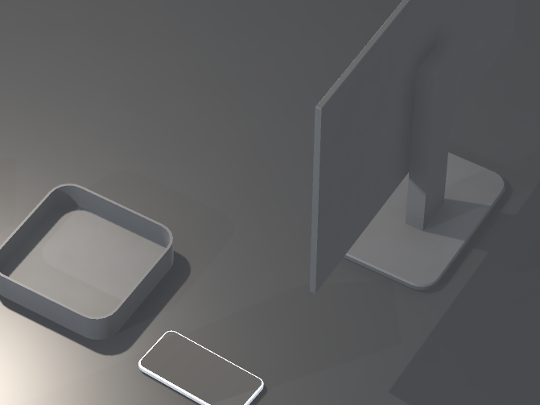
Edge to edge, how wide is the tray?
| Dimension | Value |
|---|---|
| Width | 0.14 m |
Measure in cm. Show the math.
Real size = 14.0 cm, as given
No estimate is needed, so the answer is 14.0 cm.
